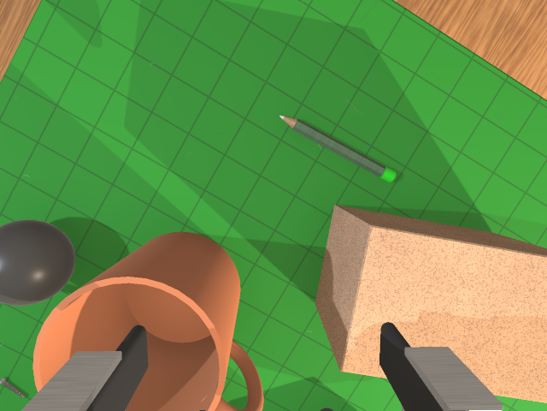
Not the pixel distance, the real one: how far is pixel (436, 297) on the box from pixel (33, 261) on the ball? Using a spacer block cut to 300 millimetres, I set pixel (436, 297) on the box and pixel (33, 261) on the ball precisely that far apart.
300 millimetres

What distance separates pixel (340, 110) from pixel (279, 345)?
Around 238 millimetres

